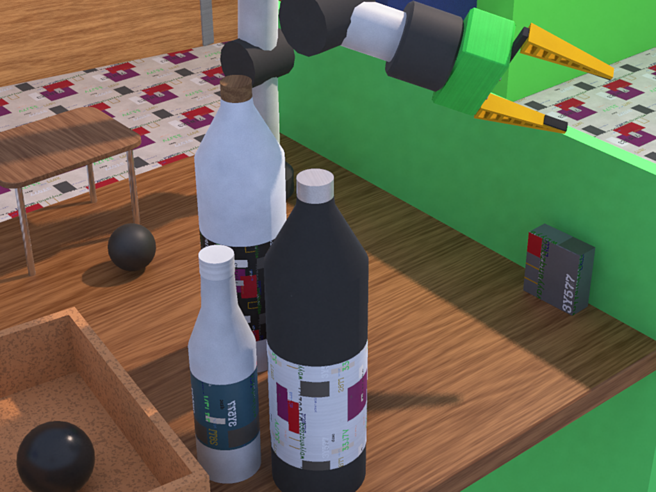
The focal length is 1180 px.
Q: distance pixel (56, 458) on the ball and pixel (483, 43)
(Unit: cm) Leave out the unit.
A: 53.7
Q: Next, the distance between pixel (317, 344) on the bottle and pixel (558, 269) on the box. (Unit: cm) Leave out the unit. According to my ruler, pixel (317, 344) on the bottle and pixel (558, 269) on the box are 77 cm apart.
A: 77
